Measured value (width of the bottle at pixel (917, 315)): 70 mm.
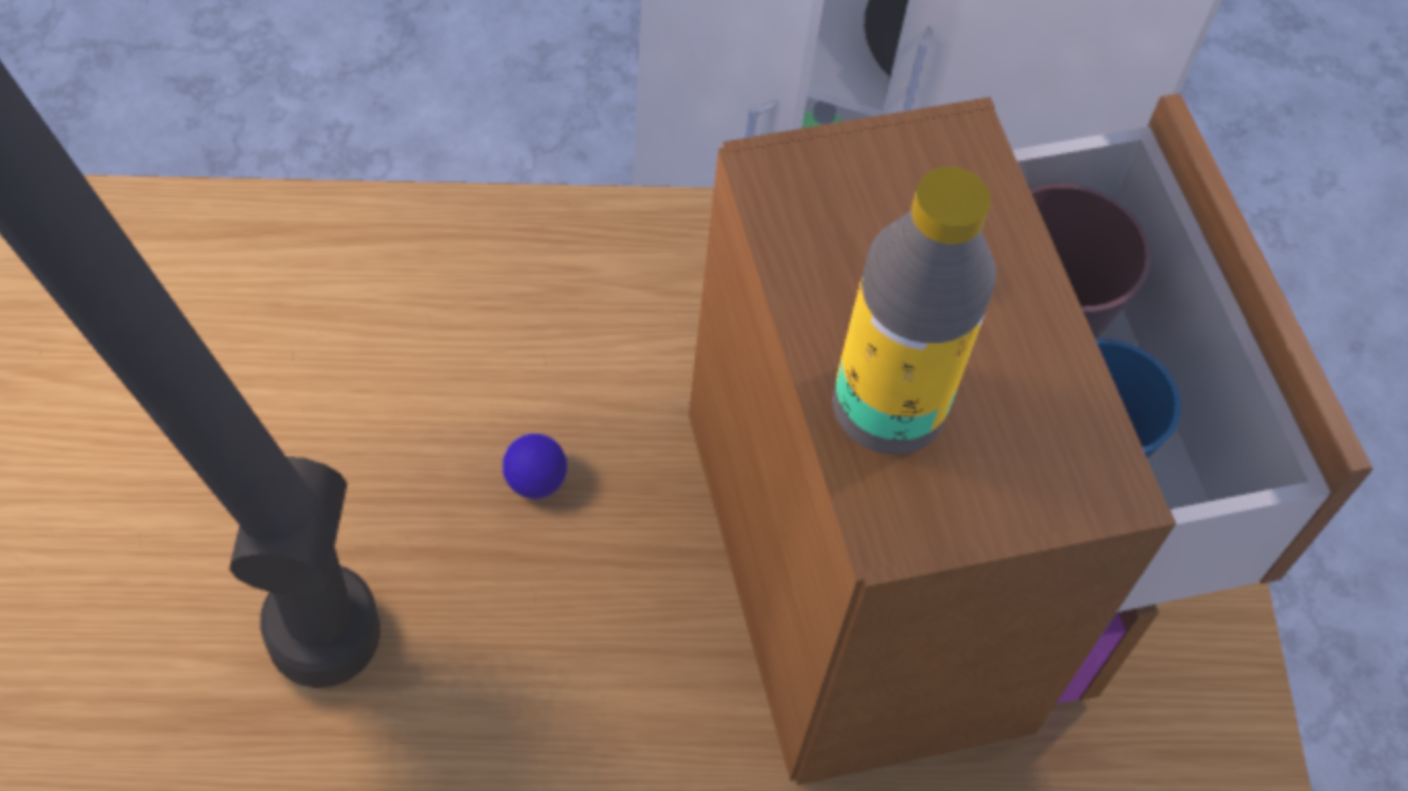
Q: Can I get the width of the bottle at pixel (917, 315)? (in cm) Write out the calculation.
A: Physical size ≈ 7.0 cm (from the question)
So the width is 7.0 cm.
